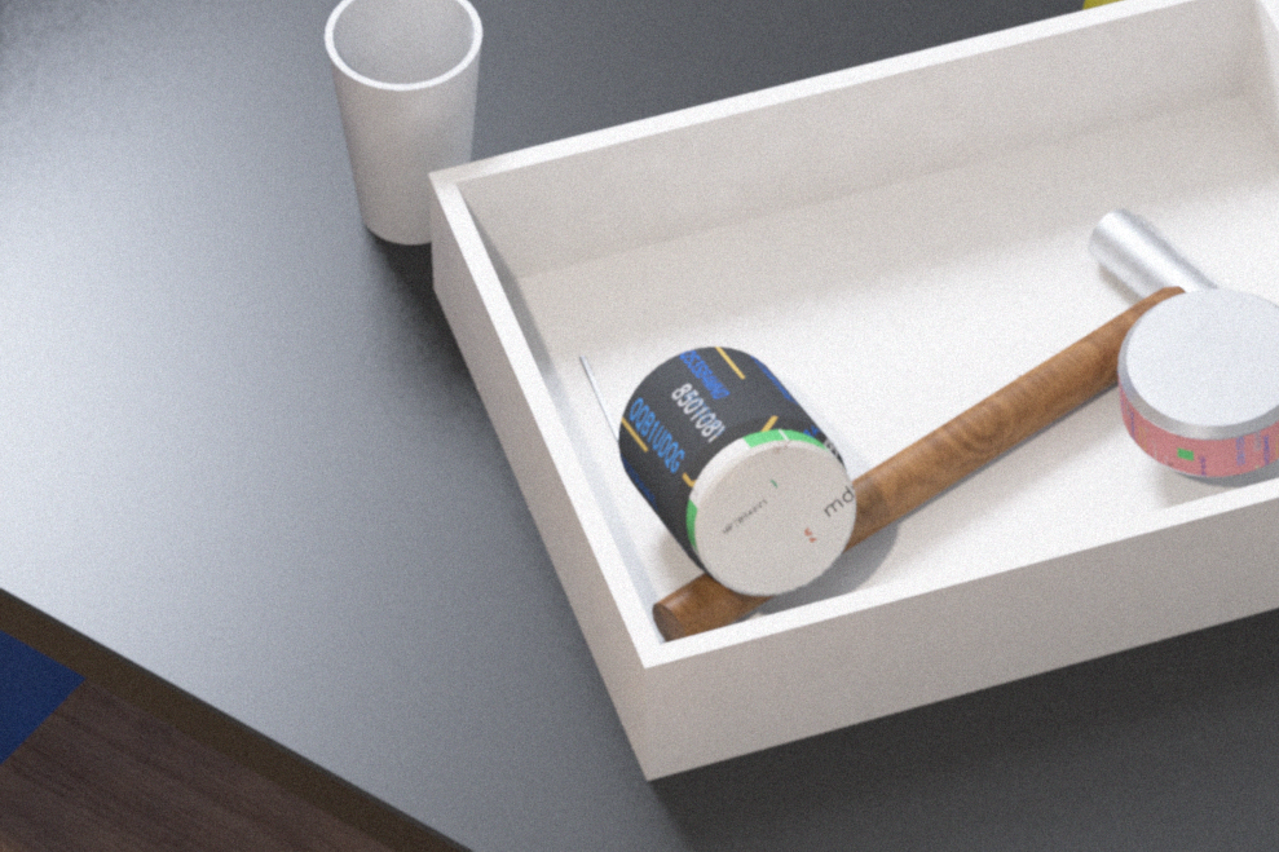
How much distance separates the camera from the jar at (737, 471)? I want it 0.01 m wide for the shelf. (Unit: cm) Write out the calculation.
Real size ≈ 7.6 cm
Edges: (669, 530), (807, 412)
Size in the image = √((807 − 669)² + (530 − 412)²) = 182 px
Focal length ≈ 6420 px
Depth = focal length × real size ÷ size in the image = 6420 × 7.6 ÷ 182 = 268.1 cm
